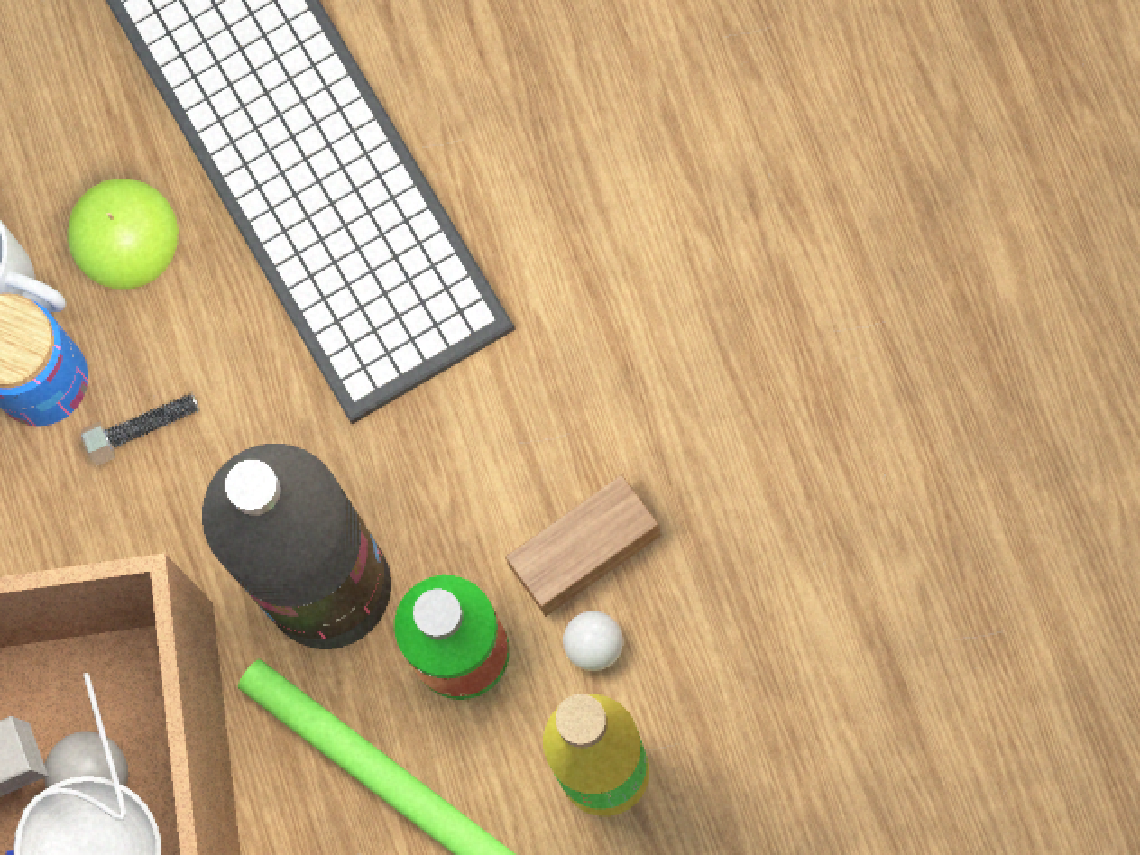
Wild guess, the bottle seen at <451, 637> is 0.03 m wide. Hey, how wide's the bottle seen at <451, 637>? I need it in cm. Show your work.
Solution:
Depth ≈ 208.3 cm
Edge pixels: (408, 659), (496, 615)
Span in pixels = √((496 − 408)² + (659 − 615)²) = 98 px
Focal length ≈ 3250 px
Physical span = depth × span in pixels ÷ focal length = 208.3 × 98 ÷ 3250 = 6.3 cm
